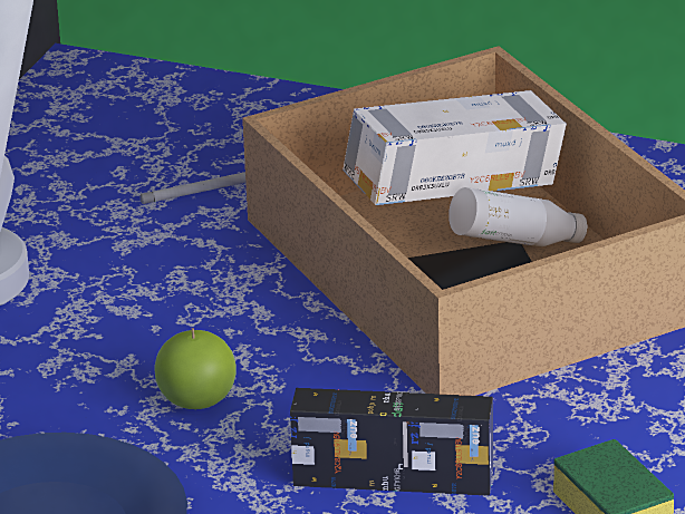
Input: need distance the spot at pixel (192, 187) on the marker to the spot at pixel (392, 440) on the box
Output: about 58 centimeters
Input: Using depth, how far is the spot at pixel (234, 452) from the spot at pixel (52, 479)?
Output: about 17 centimeters
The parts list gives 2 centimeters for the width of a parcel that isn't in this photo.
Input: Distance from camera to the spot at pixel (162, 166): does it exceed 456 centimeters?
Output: no
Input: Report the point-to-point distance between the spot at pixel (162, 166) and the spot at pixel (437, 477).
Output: about 67 centimeters
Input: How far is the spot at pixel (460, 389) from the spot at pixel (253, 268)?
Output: about 32 centimeters
